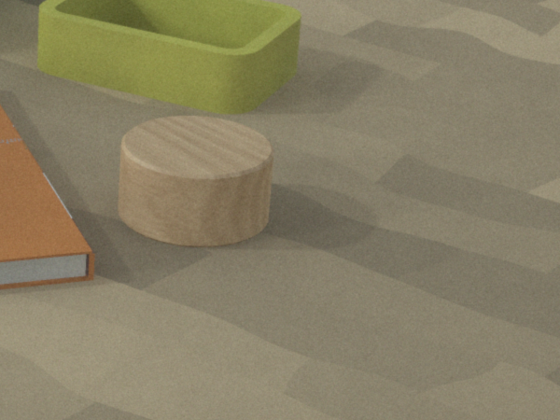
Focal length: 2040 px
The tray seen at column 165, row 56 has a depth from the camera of 864 mm.
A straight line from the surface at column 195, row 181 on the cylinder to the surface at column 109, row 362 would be 95 mm long.
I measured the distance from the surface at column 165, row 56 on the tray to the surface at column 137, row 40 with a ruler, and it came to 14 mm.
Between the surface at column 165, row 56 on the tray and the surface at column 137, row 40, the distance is 14 mm.
